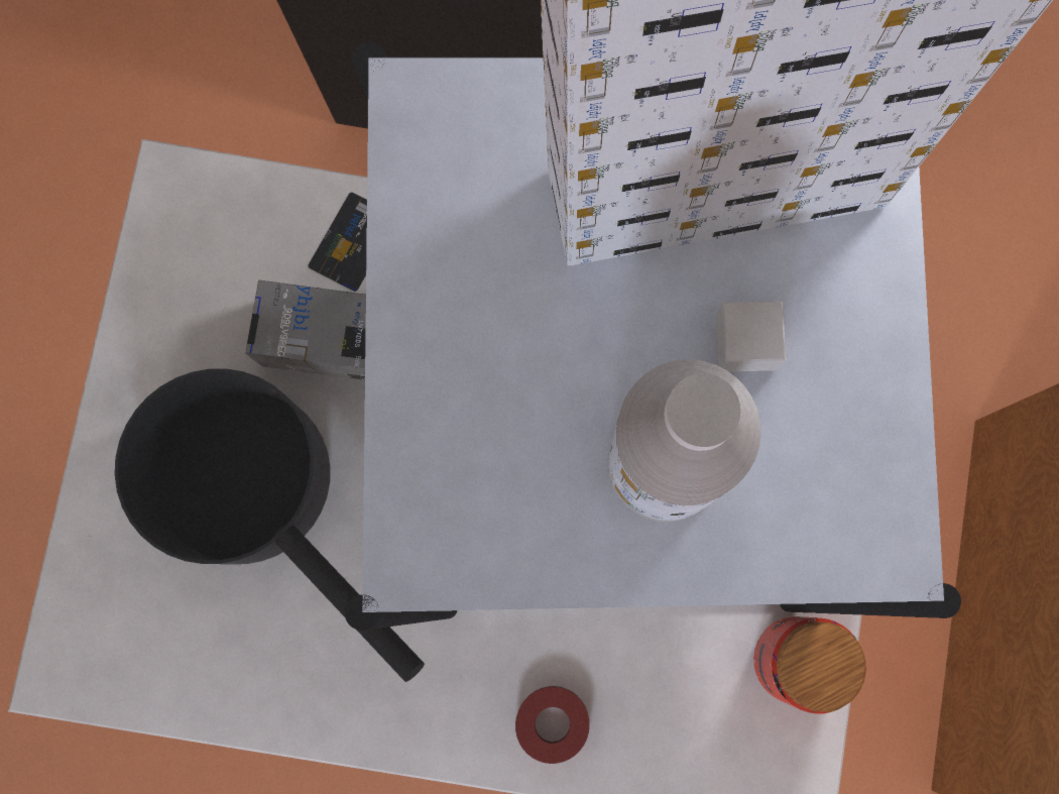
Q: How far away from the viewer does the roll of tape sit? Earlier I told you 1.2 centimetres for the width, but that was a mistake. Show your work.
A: Actual span ≈ 6.6 cm
Edge pixels: (515, 724), (589, 724)
Span in the image = 589 − 515 = 74 px
Focal length ≈ 1290 px
Depth = focal length × actual span ÷ span in the image = 1290 × 6.6 ÷ 74 = 115.1 cm
